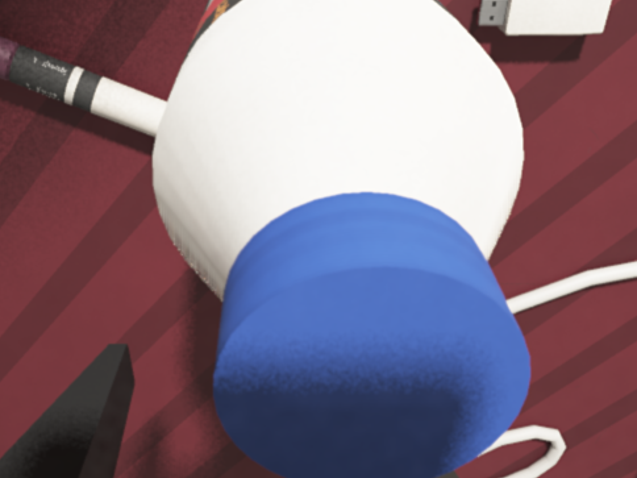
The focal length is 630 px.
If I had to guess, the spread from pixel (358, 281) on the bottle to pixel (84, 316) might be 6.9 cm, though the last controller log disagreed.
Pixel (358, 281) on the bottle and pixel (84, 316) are 19.9 cm apart.
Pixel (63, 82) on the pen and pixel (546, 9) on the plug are 13.1 cm apart.
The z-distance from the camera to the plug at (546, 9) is 17 cm.
